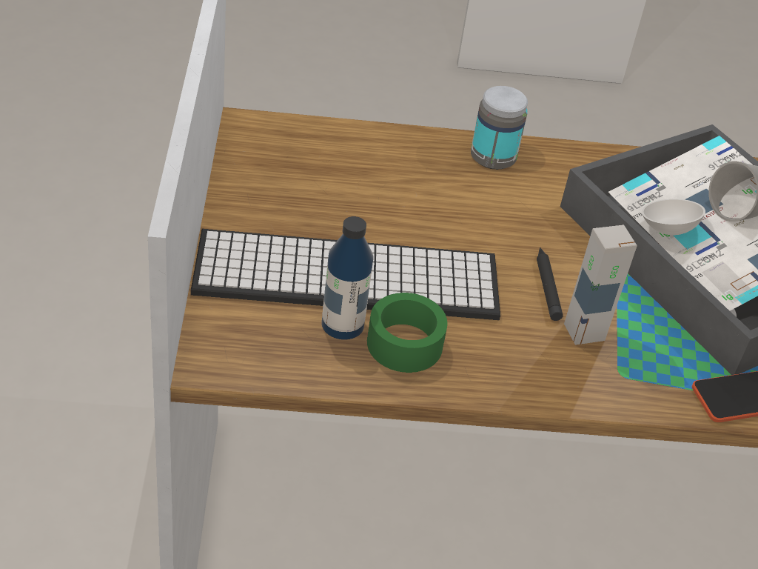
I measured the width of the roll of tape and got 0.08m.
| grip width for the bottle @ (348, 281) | 0.05m |
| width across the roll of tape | 0.08m |
